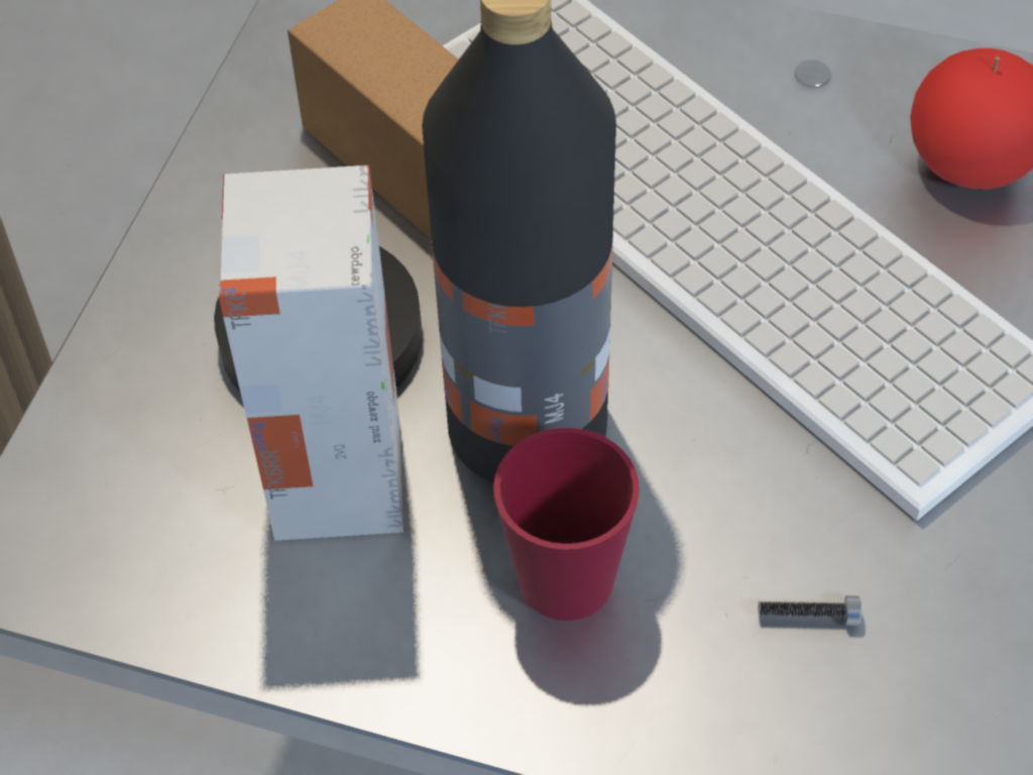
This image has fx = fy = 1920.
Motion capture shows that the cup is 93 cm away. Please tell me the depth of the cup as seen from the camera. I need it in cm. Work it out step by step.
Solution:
Depth = 93.0 cm (from the question)
So the depth is 93.0 cm.
